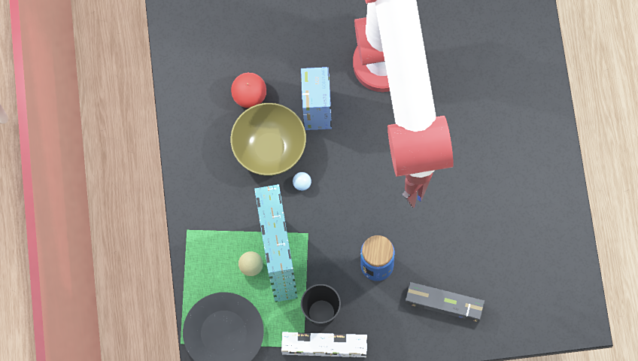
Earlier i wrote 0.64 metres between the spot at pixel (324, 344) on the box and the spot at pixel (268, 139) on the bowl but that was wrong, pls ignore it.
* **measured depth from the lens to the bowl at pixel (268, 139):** 4.24 metres
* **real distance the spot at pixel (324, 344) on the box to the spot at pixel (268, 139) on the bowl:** 0.52 metres
